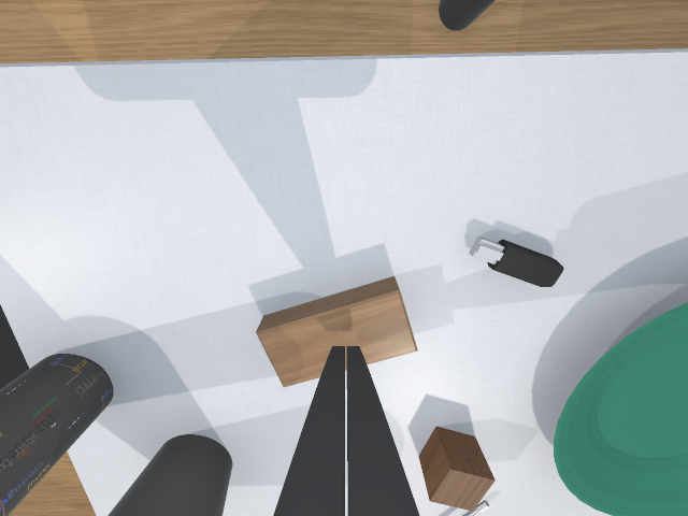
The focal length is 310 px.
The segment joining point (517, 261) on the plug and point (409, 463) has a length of 18.9 cm.
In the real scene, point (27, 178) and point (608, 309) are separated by 36.5 cm, point to point.
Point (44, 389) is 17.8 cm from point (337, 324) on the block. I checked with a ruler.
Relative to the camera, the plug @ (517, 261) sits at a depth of 17.9 cm.
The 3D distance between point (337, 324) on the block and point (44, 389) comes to 17.8 cm.
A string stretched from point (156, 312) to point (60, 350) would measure 7.9 cm.
